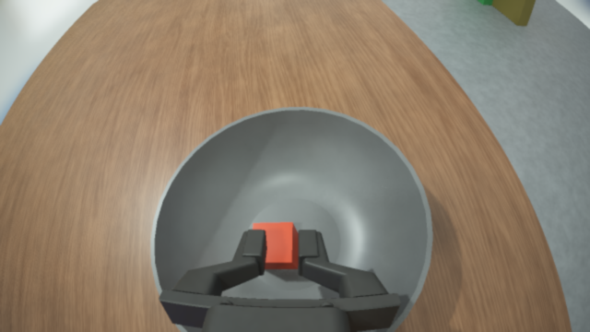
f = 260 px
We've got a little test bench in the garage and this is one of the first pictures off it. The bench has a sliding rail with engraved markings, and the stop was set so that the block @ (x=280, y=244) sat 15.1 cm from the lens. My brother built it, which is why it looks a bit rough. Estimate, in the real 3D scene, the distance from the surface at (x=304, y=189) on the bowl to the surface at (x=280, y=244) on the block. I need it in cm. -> 5.5 cm
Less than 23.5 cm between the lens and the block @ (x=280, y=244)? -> yes
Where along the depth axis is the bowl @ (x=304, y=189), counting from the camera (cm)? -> 19.5 cm
